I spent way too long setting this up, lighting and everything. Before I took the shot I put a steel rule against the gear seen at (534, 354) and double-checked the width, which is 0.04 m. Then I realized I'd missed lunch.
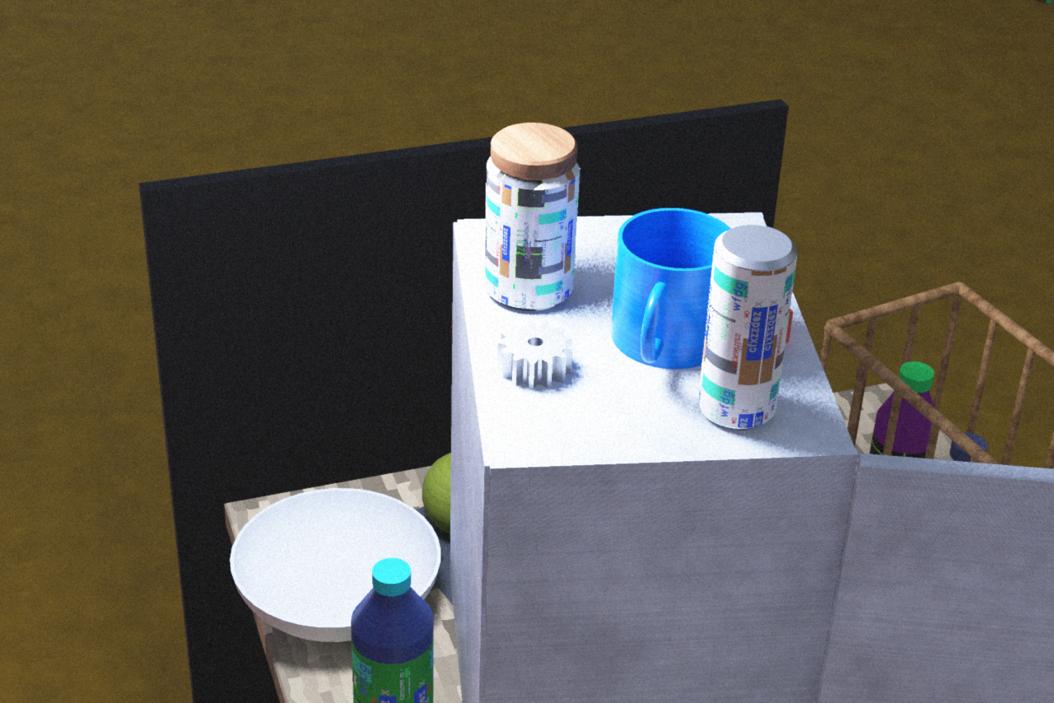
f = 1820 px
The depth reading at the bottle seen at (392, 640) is 1.1 m.
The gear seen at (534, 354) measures 0.04 m across.
